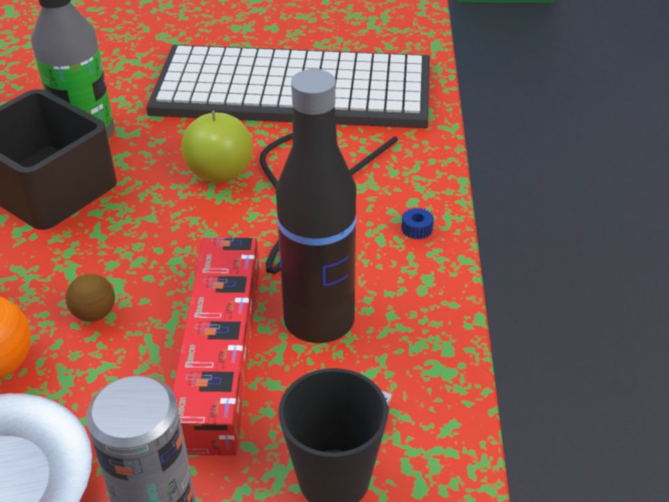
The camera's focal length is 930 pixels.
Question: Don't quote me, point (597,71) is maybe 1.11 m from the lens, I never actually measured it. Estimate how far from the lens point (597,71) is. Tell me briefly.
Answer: Depth: 2.44 m.

